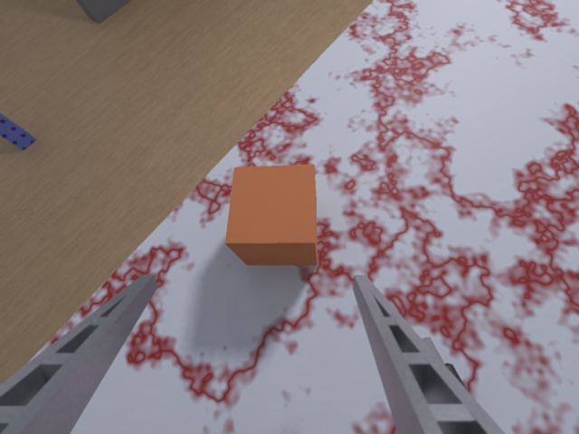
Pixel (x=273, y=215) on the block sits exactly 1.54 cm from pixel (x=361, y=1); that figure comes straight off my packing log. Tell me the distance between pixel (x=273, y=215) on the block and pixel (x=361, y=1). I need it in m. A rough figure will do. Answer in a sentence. It looks closer to 1.54 m, so I'd double-check that 1.54 cm.
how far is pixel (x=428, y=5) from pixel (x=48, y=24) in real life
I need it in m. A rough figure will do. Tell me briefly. About 2.02 m, straight-line.
